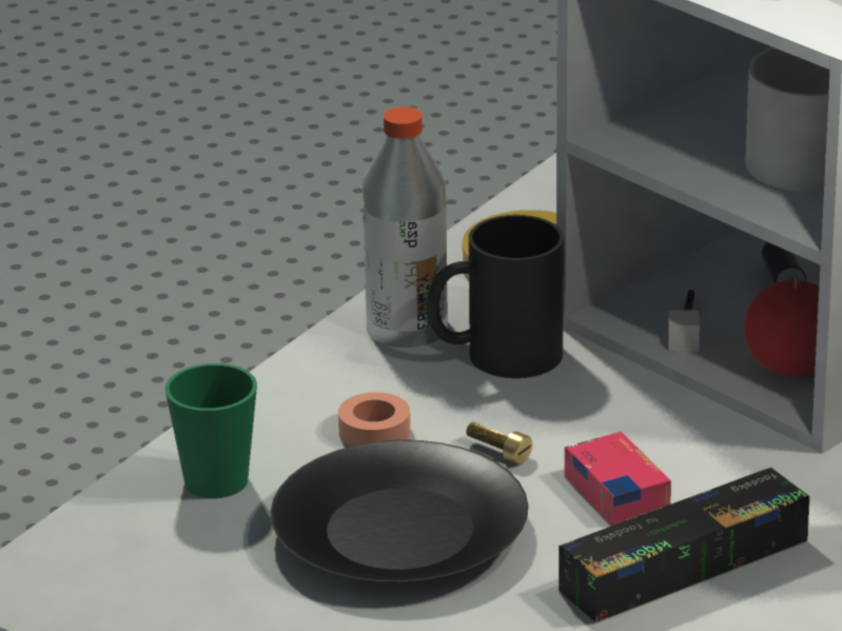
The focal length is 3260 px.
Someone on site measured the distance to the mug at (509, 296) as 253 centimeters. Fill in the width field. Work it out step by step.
Depth ≈ 253.0 cm (given)
Opposite edges: (428, 296), (563, 296)
Apparent size = 563 − 428 = 135 px
True size = depth × apparent size / focal length = 253.0 × 135 / 3260 = 10.5 cm
